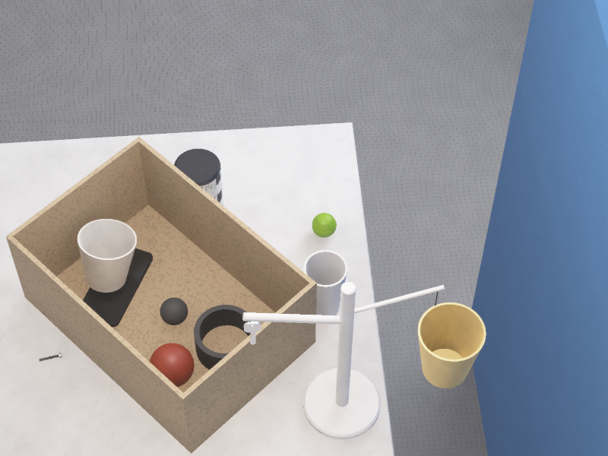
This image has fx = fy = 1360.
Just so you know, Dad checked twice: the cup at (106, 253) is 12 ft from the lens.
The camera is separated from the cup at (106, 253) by 12 ft.
